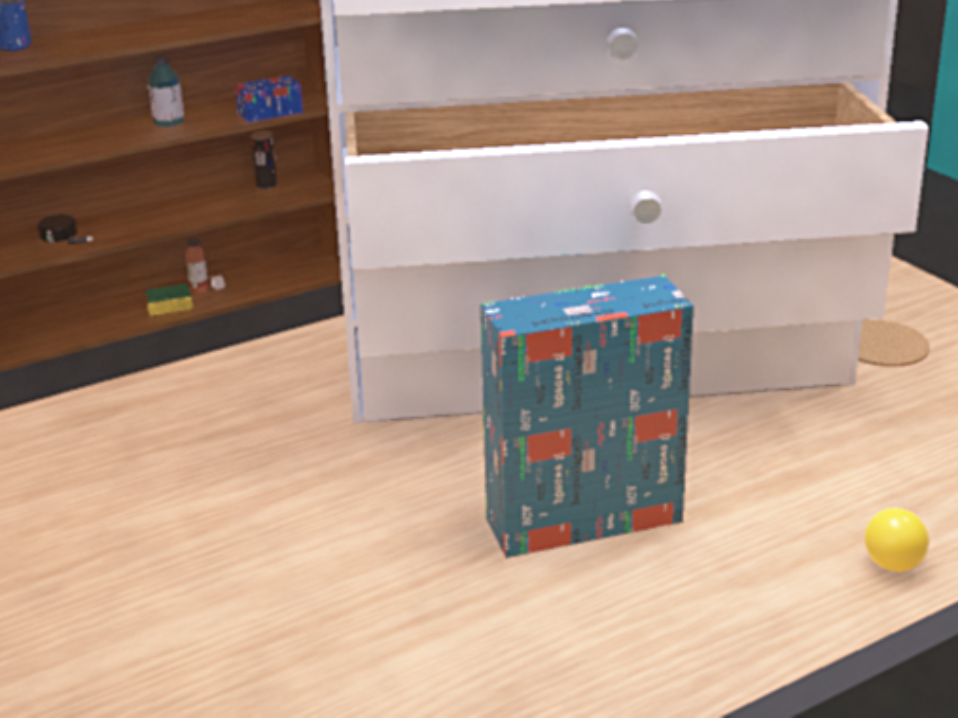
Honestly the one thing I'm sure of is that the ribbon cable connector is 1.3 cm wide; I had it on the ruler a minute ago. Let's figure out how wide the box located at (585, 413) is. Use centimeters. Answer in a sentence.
I'd say 18 cm.
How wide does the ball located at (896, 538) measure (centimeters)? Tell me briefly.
5 cm, roughly.
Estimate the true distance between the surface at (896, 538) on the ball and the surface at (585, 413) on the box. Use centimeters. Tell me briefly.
Estimated: 27 cm.
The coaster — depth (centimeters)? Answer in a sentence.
It's 149 cm away.
